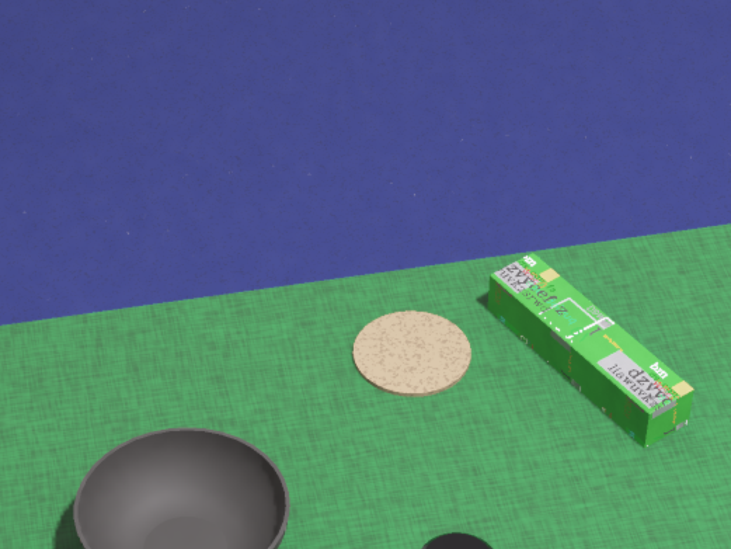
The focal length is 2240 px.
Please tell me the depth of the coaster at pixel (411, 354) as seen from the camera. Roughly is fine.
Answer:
1.8 m
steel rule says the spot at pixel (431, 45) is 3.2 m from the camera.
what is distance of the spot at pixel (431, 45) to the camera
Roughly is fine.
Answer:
3.2 m
